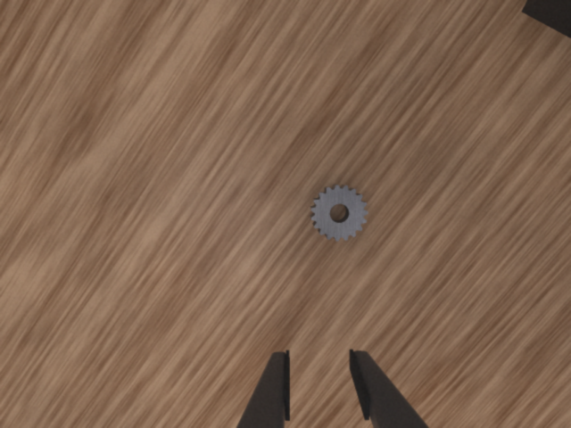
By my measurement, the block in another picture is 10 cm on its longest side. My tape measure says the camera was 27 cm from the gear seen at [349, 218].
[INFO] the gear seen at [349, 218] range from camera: 27 cm
